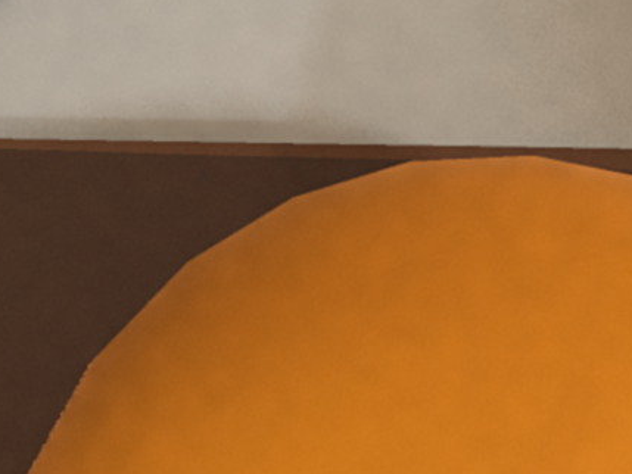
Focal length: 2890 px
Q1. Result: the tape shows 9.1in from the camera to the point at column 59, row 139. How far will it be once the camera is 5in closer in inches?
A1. 4.1in

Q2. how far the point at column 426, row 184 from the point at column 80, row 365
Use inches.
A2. about 2.2in

